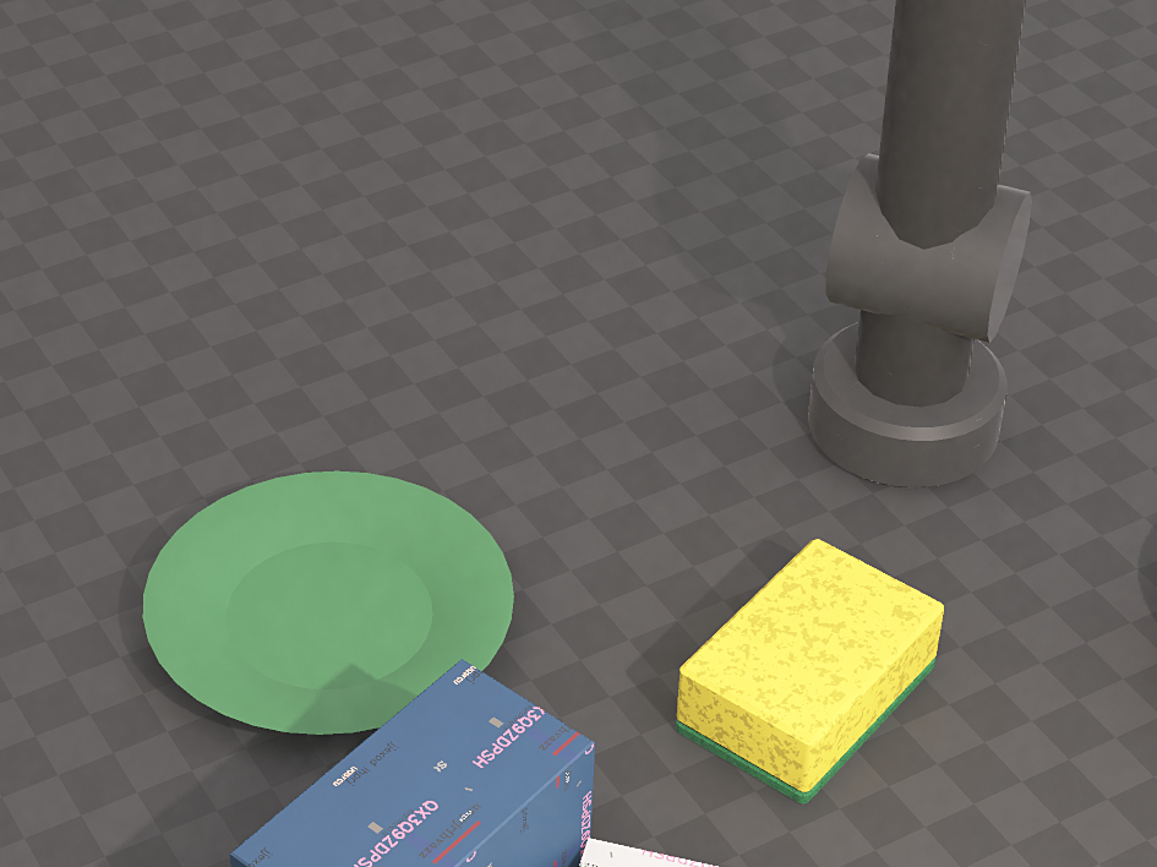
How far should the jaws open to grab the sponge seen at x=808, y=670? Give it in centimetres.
7 centimetres
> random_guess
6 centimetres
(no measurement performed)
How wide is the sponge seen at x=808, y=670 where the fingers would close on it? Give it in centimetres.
7 centimetres
